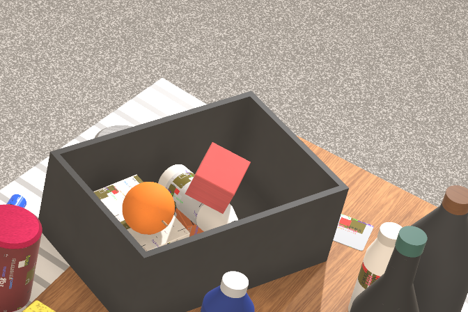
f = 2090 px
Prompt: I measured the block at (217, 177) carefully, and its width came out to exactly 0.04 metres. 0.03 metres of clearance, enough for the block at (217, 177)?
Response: No

